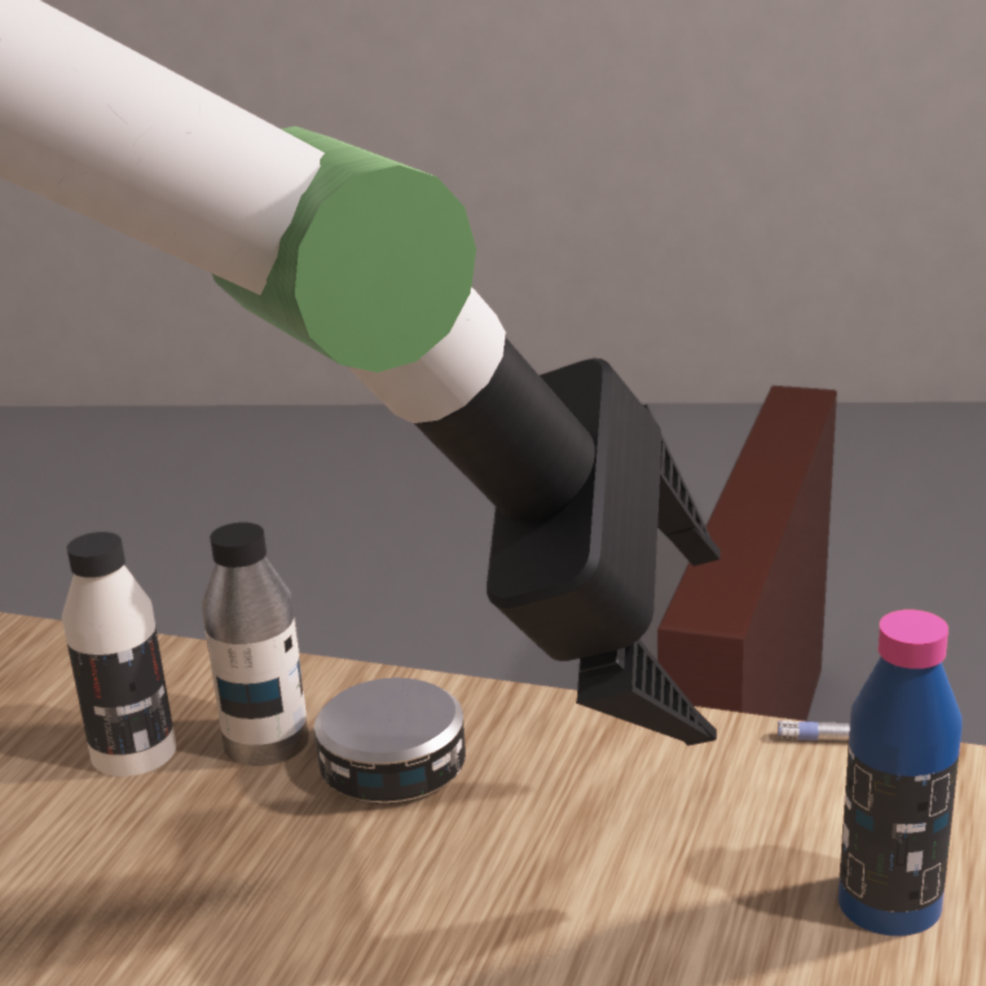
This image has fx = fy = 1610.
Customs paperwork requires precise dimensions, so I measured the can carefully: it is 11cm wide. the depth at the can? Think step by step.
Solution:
Actual span = 11.0 cm, as given
Edges: (317, 748), (464, 733)
Span in the image = √((464 - 317)² + (748 - 733)²) = 148 px
Distance from the camera = focal length × actual span / span in the image = 1610 × 11.0 / 148 = 119.7 cm
